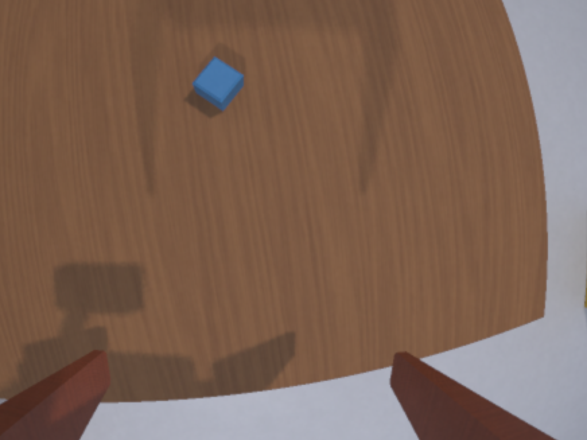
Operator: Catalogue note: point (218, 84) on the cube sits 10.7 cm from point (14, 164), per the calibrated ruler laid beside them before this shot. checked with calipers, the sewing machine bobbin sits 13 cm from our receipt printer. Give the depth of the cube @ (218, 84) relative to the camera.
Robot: 12.4 cm
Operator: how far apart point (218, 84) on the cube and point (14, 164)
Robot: 10.7 cm
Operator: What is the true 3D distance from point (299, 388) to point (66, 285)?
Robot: 72.8 cm
